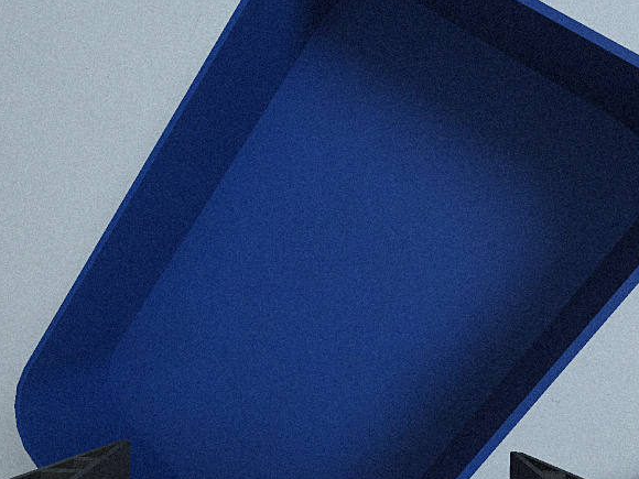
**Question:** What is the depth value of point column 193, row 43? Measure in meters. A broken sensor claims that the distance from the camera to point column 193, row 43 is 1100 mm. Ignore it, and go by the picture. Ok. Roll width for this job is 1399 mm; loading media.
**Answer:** 0.288

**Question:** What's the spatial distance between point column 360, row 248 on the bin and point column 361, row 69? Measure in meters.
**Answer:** 0.088

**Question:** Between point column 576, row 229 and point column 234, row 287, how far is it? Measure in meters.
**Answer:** 0.171

